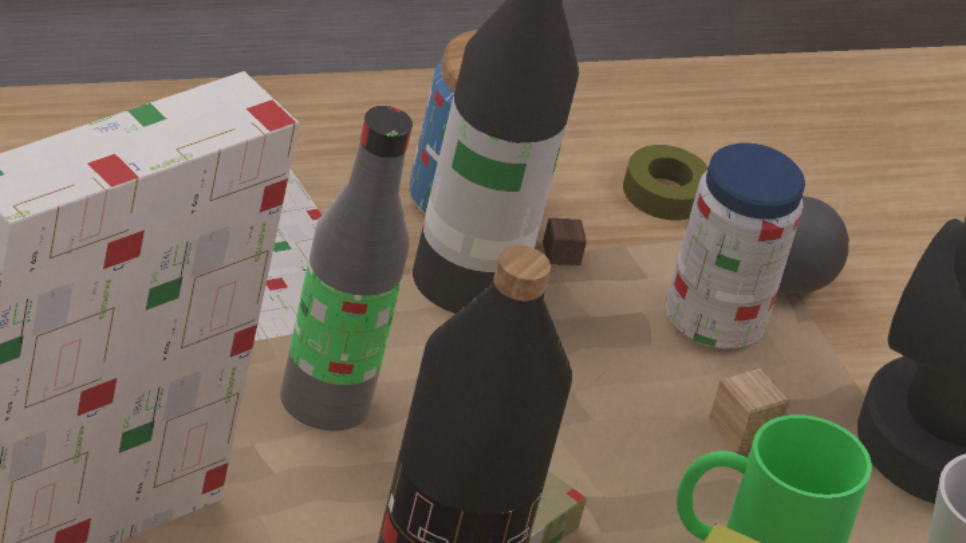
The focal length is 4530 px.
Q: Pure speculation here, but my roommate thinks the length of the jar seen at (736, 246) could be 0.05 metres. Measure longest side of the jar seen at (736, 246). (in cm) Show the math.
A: Depth ≈ 302.4 cm
Opposite edges: (706, 344), (765, 146)
Apparent size = √((765 - 706)² + (344 - 146)²) = 207 px
Real size = depth · apparent size / focal length = 302.4 · 207 / 4530 = 13.8 cm
